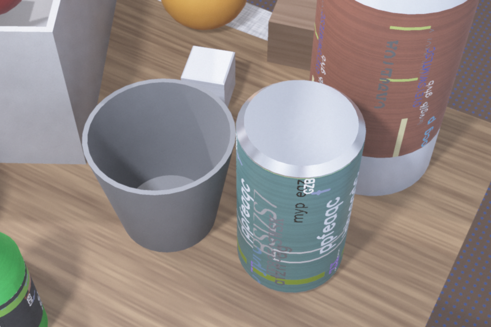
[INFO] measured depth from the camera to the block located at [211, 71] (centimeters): 54.1
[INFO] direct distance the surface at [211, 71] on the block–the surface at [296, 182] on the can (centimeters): 18.3
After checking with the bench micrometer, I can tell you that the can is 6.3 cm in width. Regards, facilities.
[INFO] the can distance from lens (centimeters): 38.3
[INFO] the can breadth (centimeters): 6.3
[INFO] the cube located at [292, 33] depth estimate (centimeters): 56.6
